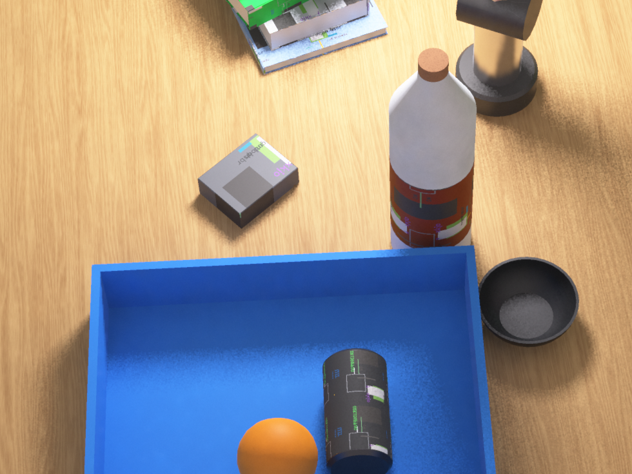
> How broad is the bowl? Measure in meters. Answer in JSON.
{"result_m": 0.1}
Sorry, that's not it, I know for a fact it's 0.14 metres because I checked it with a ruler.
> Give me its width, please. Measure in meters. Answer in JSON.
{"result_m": 0.14}
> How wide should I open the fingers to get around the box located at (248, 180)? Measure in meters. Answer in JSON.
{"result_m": 0.13}
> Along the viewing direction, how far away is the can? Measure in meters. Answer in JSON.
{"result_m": 2.68}
